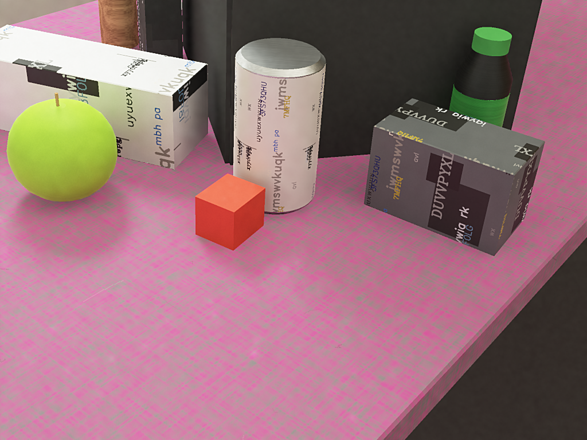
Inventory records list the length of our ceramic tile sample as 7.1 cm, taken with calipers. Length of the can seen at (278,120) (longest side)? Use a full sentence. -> Along its longest axis, the can seen at (278,120) measures 13.3 cm.
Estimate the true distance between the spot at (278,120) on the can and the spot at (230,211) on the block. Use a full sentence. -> As the crow flies, the spot at (278,120) on the can to the spot at (230,211) on the block is 7.5 cm.
